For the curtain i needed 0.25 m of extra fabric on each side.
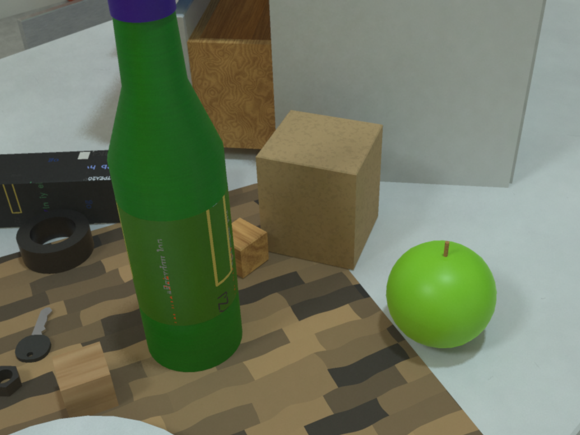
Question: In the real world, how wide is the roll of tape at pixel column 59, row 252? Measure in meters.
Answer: 0.048

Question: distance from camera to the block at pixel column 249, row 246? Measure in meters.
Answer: 0.497

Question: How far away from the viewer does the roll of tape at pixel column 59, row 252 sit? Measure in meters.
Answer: 0.506

